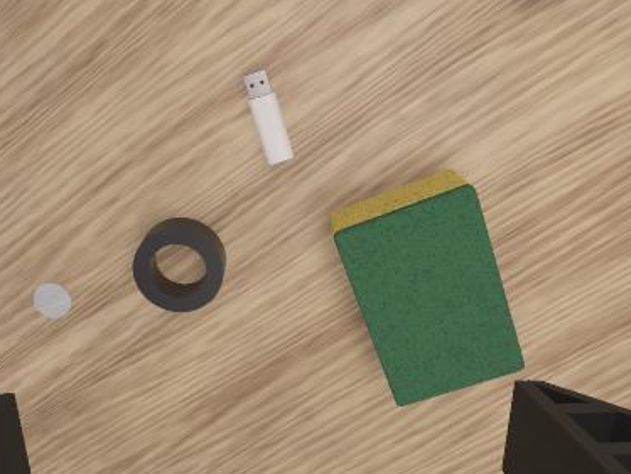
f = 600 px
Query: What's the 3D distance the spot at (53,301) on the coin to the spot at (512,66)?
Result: 284mm
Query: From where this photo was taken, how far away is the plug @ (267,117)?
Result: 308mm
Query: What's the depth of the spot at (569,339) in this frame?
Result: 372mm
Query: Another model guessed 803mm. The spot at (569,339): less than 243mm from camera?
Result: no
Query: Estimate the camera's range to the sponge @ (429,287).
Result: 312mm
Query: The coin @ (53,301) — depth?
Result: 342mm
